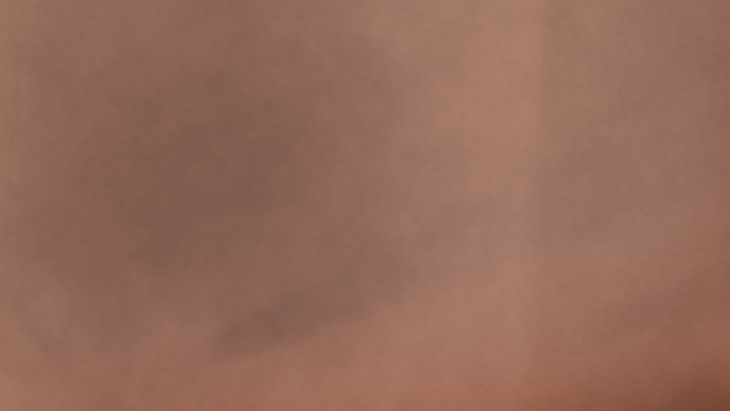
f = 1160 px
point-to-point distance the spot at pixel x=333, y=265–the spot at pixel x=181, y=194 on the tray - 26 mm
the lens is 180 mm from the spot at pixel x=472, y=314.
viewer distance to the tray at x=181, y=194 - 163 mm
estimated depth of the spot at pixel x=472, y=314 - 180 mm
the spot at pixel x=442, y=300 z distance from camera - 178 mm
